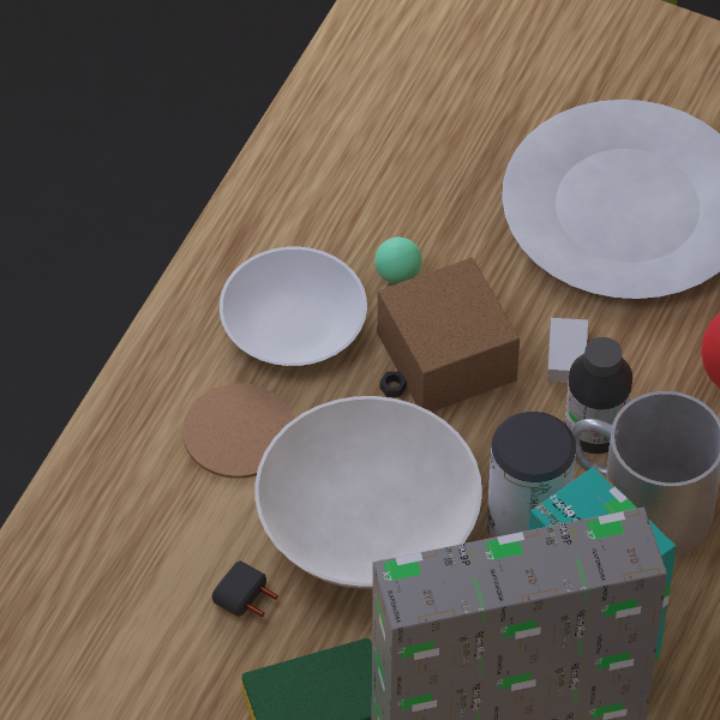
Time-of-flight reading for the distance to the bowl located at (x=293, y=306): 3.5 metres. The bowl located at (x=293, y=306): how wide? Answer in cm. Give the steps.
Distance from the camera = 350.0 cm (as stated)
Edges: (220, 306), (366, 306)
Apparent size = 366 − 220 = 146 px
Focal length ≈ 3280 px
Real size = distance from the camera × apparent size / focal length = 350.0 × 146 / 3280 = 15.6 cm
